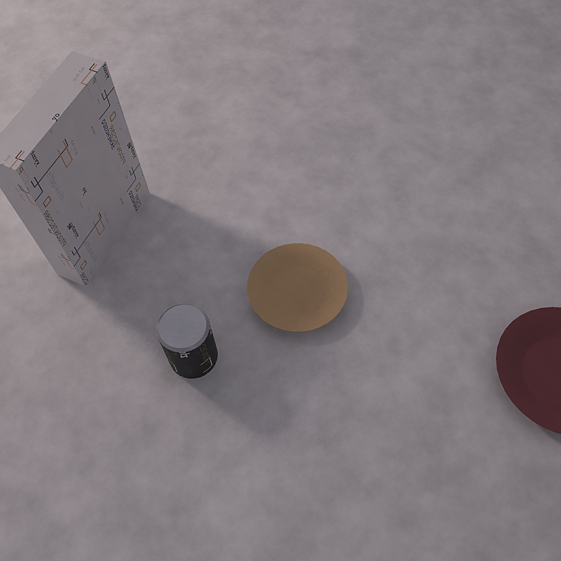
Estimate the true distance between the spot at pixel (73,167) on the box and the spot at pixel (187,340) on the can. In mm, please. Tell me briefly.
~292 millimeters
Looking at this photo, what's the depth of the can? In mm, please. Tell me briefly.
Depth: 875 millimeters.
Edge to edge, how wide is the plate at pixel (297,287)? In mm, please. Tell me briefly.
I'd estimate 159 millimeters.
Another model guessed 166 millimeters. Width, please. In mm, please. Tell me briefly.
About 159 millimeters across.
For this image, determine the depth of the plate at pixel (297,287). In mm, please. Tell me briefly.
I'd say 1032 millimeters.
